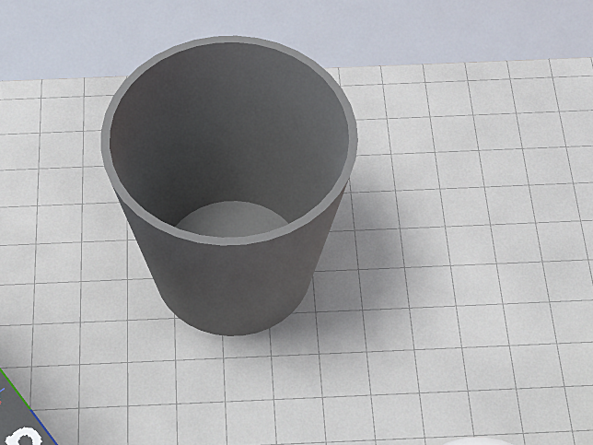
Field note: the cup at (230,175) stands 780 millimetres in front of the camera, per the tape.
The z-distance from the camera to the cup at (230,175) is 780 millimetres.
